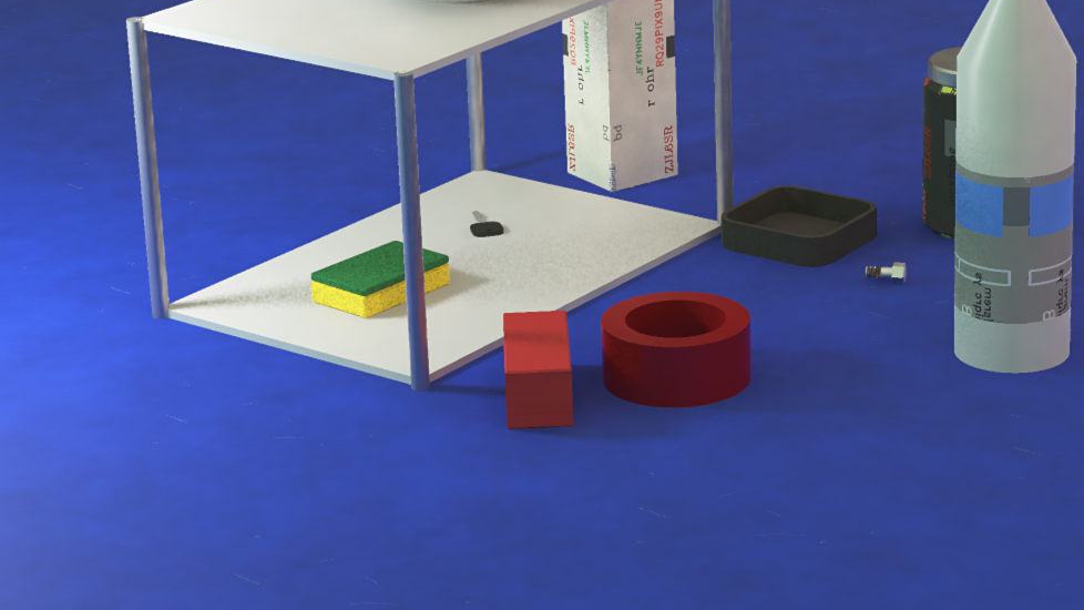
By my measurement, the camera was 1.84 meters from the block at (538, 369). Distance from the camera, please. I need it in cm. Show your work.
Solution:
Distance from the camera = 184.0 cm (your figure)
No estimate is needed, so the answer is 184.0 cm.
